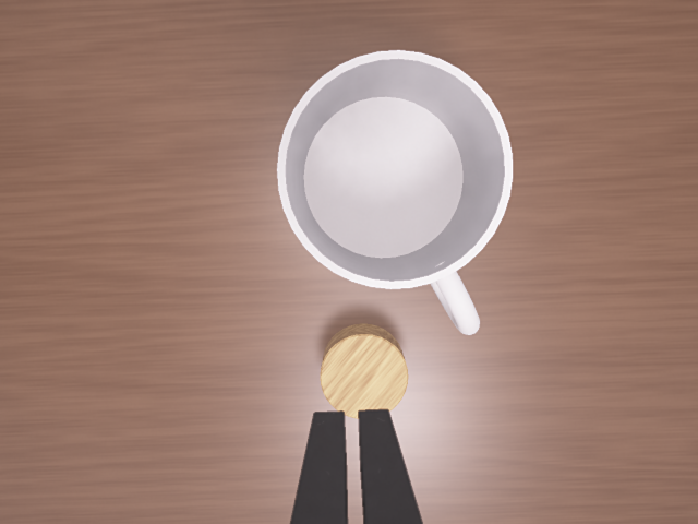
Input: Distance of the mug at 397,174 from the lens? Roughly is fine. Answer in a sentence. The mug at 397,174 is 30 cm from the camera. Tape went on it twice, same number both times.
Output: That's 30 cm.
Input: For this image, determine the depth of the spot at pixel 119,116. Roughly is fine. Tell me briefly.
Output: 30 cm from the camera.
